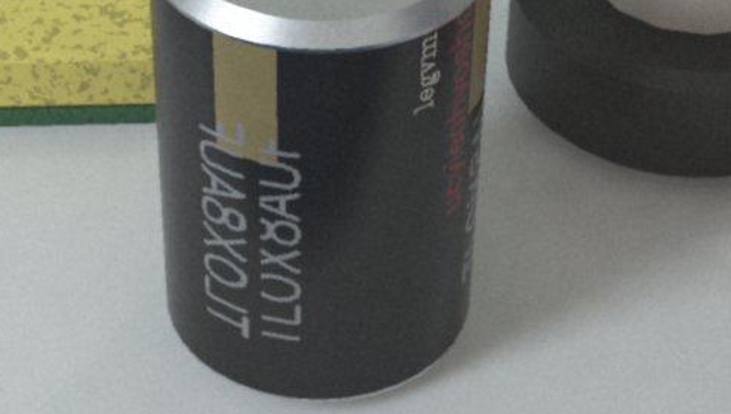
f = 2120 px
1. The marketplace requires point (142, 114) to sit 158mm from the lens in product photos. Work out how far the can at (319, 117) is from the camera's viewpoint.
The range from the camera to the can at (319, 117) is 436mm.
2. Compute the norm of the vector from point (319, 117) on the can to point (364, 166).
As the crow flies, point (319, 117) on the can to point (364, 166) is 17mm.
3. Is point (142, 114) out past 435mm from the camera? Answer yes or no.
Yes.
